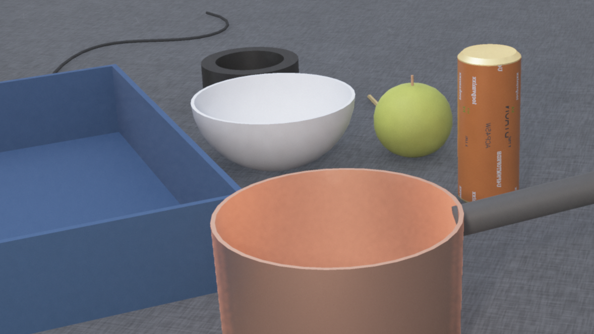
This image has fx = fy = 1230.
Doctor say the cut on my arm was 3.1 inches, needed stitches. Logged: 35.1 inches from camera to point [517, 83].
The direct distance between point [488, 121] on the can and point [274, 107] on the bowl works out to 9.8 inches.
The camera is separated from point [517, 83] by 35.1 inches.
